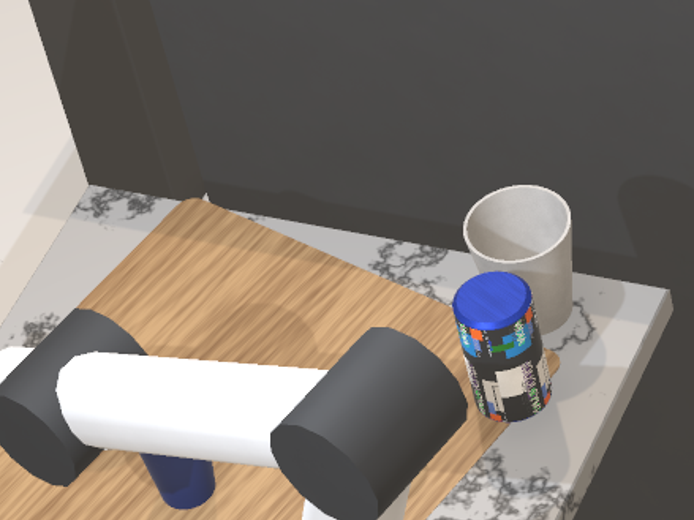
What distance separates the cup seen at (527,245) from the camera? The camera sees the cup seen at (527,245) at a depth of 10.9ft.
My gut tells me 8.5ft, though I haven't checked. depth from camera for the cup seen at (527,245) Measured from the camera, the cup seen at (527,245) is 10.9ft away.
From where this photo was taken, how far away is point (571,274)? Point (571,274) sits 10.8ft from the camera.
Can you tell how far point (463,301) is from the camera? Measured from the camera, point (463,301) is 10.4ft away.
